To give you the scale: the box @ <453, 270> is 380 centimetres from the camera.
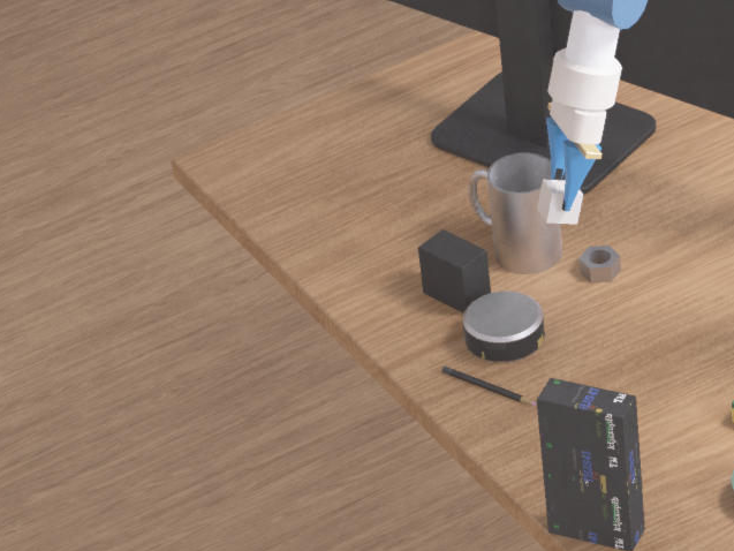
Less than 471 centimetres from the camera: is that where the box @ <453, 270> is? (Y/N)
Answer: Y
